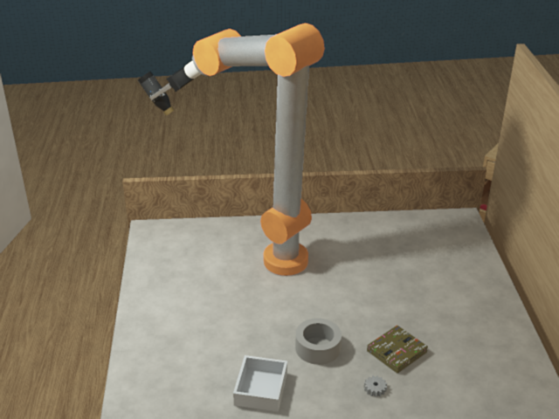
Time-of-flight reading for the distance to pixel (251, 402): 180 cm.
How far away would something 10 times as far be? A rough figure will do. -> 1800 cm
